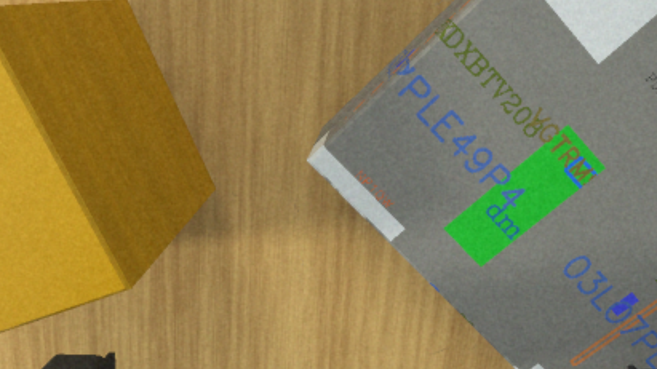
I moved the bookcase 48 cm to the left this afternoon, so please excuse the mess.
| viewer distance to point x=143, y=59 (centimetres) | 15.5 |
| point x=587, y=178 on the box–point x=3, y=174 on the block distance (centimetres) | 10.8 |
